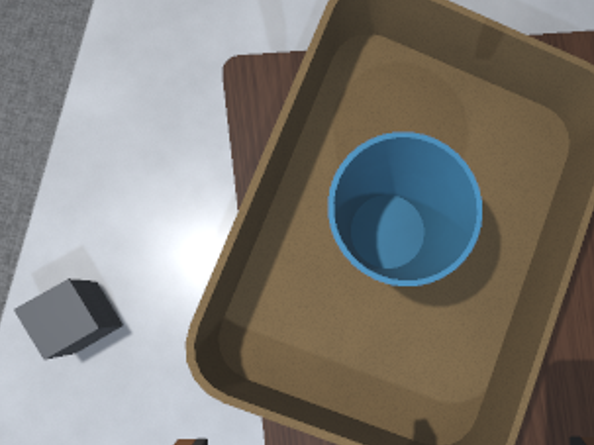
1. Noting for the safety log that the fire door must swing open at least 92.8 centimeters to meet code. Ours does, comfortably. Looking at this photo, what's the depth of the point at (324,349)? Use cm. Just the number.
31.6
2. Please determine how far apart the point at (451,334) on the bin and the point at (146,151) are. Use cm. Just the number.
24.5
